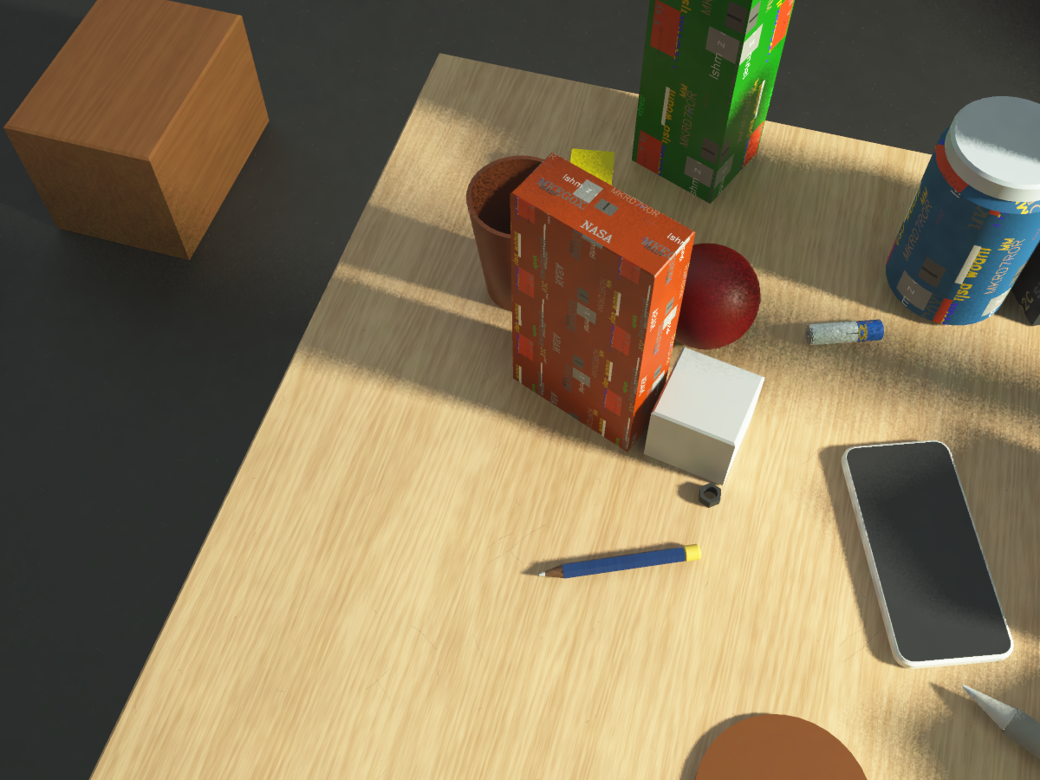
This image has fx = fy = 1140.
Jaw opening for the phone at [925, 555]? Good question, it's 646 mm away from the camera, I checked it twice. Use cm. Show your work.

Distance ~ 64.6 cm, as given
Endpoints: (869, 569), (979, 539)
Size in pixels = sqrt((979 - 869)**2 + (569 - 539)**2) = 114 px
Actual size = distance * size in pixels / focal length = 64.6 * 114 / 1140 = 6.5 cm
